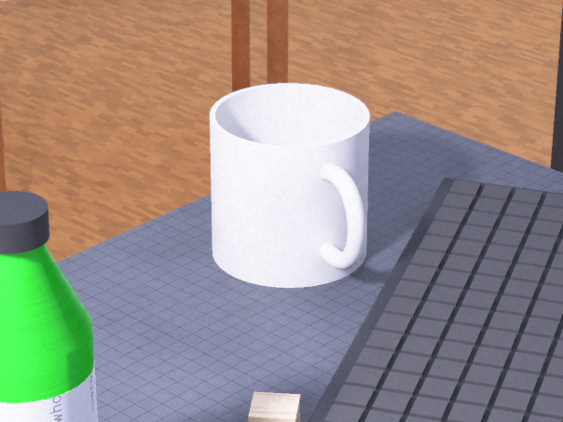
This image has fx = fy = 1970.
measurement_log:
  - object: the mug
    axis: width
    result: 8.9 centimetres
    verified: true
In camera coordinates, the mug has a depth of 109.1 centimetres.
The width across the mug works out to 8.9 centimetres.
